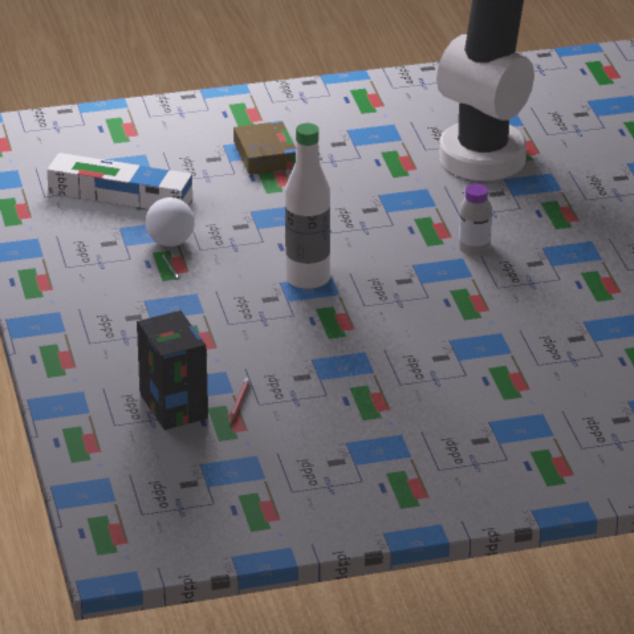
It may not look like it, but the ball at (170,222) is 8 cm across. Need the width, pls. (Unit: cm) Using the given value, 8 cm.
